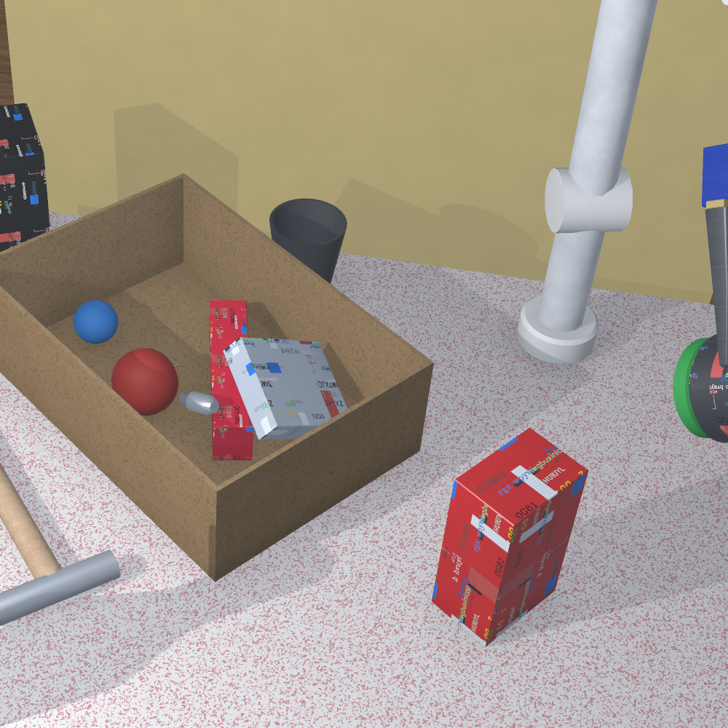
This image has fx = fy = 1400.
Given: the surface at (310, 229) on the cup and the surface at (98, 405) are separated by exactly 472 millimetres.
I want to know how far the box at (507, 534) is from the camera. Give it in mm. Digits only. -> 1368
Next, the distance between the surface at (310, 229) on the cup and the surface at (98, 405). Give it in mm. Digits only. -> 472
